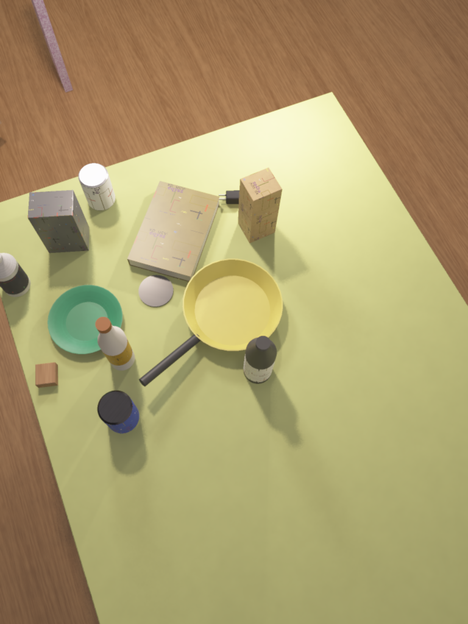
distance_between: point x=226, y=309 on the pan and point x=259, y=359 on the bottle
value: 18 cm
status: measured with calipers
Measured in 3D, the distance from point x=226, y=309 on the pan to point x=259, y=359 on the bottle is 18 cm.
